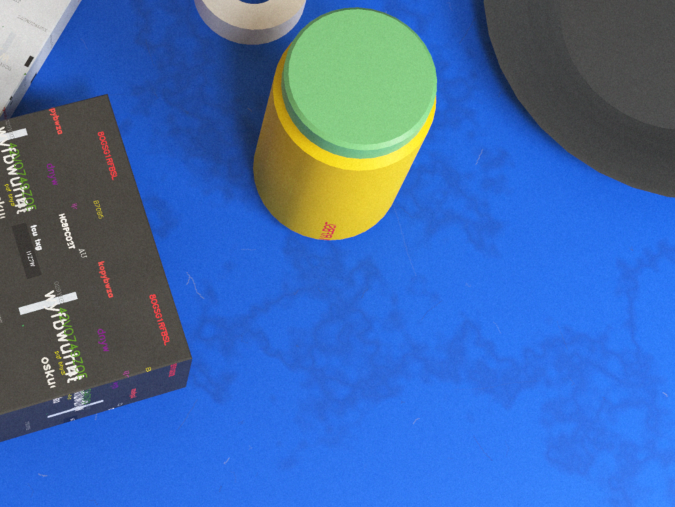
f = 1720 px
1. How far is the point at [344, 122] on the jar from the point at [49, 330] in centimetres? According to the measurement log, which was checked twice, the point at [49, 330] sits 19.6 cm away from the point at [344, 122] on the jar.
19.6 cm
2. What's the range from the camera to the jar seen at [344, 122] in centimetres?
about 90.5 cm
